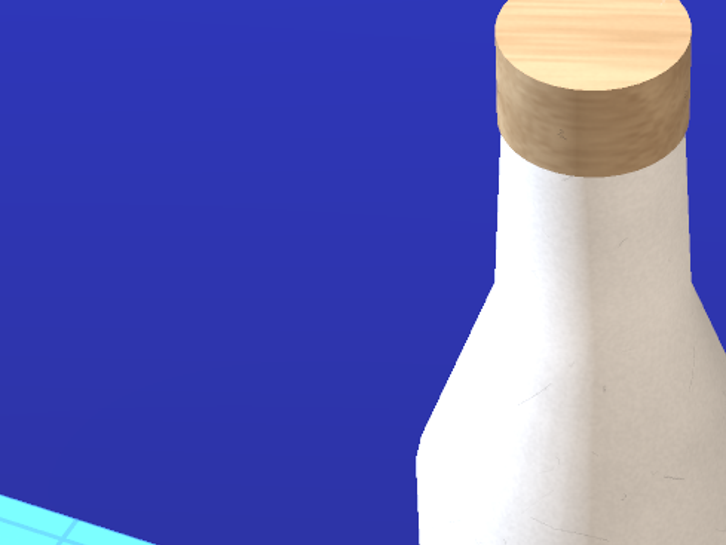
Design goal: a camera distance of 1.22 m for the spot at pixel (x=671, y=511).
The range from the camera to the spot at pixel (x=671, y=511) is 0.595 m.
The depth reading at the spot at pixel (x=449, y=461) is 0.607 m.
